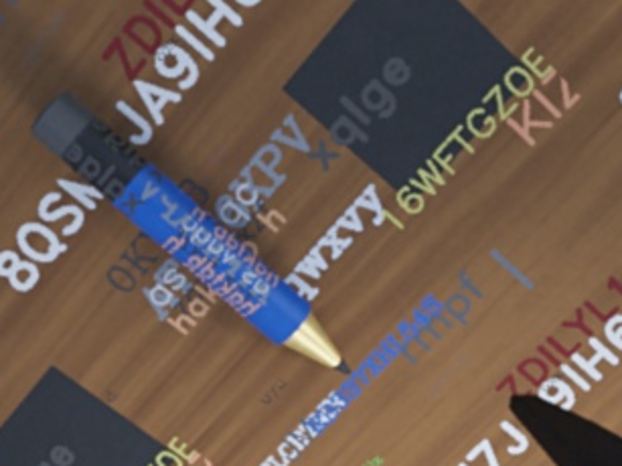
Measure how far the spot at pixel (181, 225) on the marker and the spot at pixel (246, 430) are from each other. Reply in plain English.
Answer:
Straight-line distance, the spot at pixel (181, 225) on the marker to the spot at pixel (246, 430): 7.8 centimeters.
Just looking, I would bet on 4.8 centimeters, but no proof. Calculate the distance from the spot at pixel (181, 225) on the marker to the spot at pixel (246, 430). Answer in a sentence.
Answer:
The distance from the spot at pixel (181, 225) on the marker to the spot at pixel (246, 430) is 7.8 centimeters.
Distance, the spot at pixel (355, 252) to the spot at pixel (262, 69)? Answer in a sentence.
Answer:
Measured point to point, the spot at pixel (355, 252) and the spot at pixel (262, 69) are 6.2 centimeters apart.
